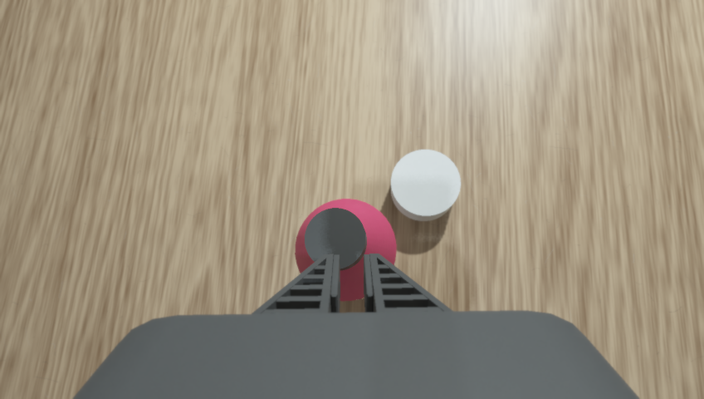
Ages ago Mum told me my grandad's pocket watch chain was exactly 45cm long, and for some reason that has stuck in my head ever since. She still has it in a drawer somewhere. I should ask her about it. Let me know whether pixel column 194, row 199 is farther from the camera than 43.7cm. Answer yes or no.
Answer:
No
